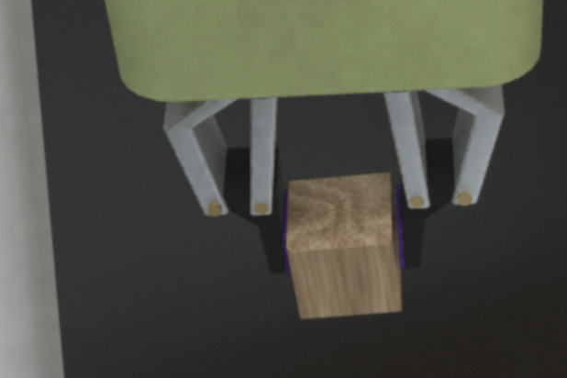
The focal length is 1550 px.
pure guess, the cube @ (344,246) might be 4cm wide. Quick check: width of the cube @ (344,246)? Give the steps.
Depth ≈ 50.3 cm
Edges: (287, 250), (397, 241)
Span in pixels = √((397 - 287)² + (250 - 241)²) = 110 px
Physical span = depth · span in pixels / focal length = 50.3 · 110 / 1550 = 3.6 cm
